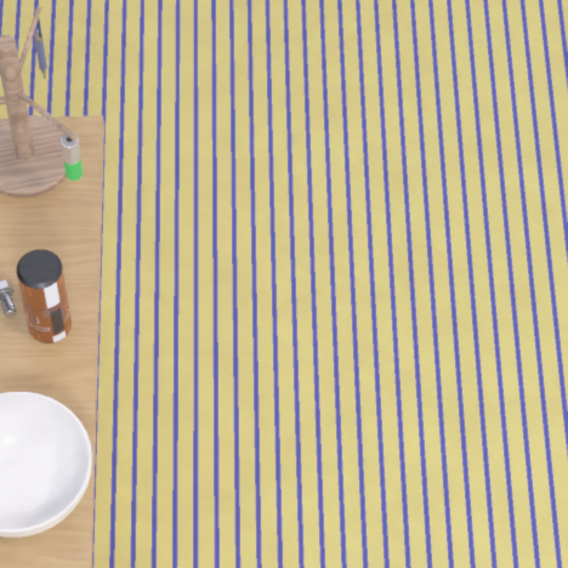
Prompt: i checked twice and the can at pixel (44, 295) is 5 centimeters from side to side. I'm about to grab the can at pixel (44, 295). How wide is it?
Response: 5 centimeters

